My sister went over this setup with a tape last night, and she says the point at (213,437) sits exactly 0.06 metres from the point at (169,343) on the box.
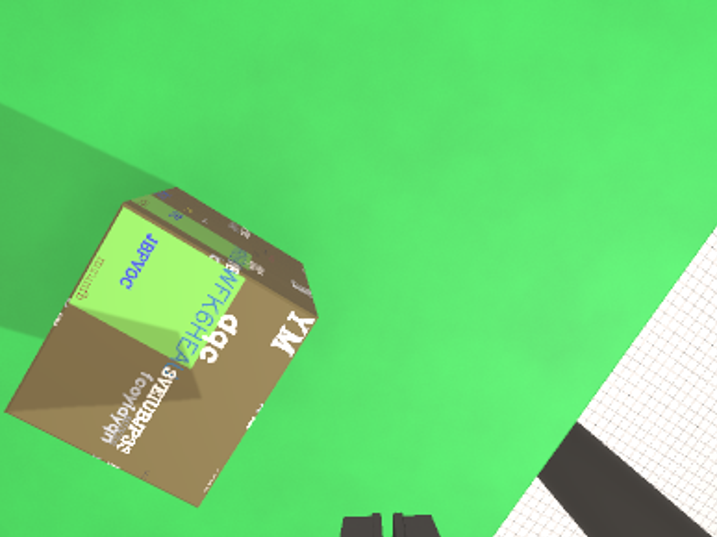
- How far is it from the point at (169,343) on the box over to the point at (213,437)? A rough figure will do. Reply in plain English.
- Straight line: 0.06 metres.
